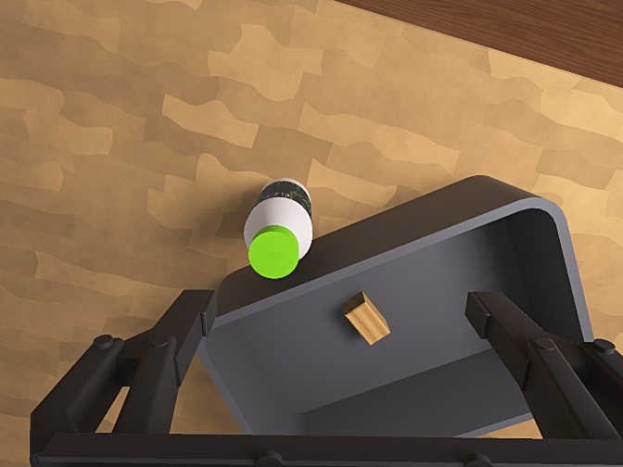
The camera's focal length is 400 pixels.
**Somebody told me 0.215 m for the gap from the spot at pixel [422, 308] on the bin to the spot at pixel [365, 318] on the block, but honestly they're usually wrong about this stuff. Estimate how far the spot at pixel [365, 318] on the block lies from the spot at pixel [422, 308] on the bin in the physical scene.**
0.064 m

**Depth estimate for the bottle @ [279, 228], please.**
0.24 m

